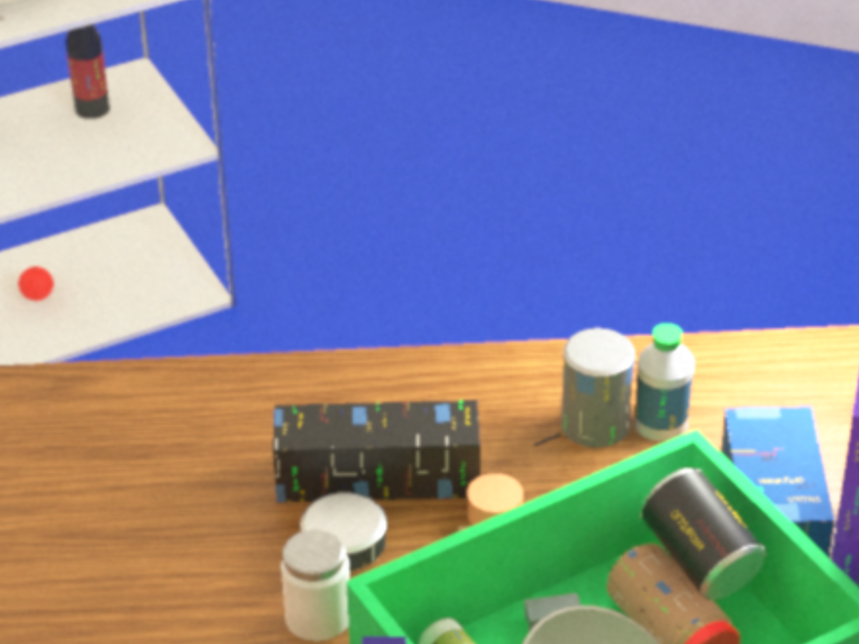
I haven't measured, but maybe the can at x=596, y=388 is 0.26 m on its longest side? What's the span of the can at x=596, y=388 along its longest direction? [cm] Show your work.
Distance ≈ 241.9 cm
Edge pixels: (595, 447), (599, 331)
Size in the image = √((599 − 595)² + (447 − 331)²) = 116 px
Focal length ≈ 2300 px
True size = distance × size in the image / focal length = 241.9 × 116 / 2300 = 12.2 cm
